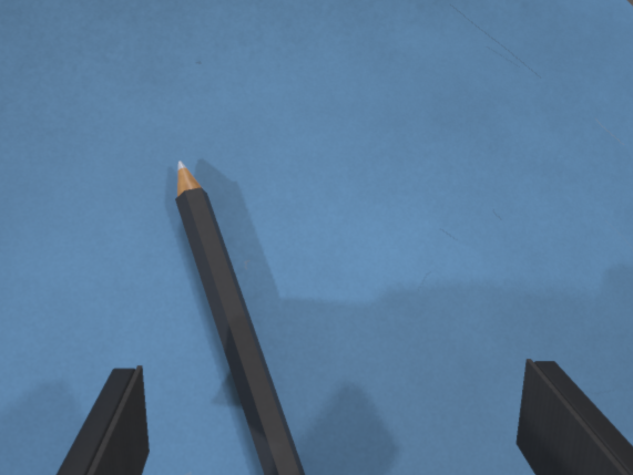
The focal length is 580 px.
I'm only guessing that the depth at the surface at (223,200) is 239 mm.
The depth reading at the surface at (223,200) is 152 mm.
